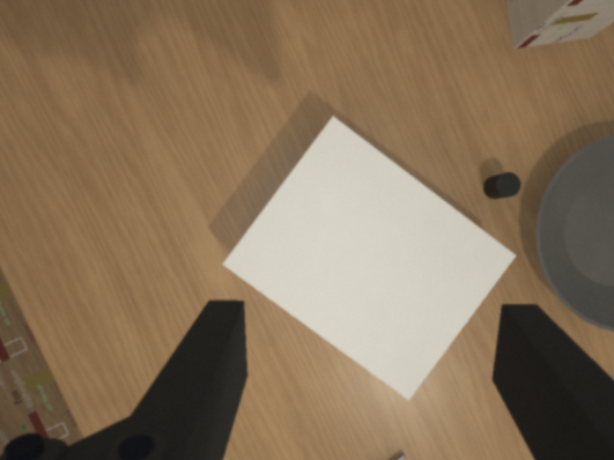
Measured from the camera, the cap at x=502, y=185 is 34 cm away.
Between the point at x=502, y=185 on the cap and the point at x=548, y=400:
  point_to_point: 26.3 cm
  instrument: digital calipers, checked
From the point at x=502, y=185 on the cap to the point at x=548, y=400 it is 26.3 cm.
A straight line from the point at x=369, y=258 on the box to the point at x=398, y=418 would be 13.3 cm long.
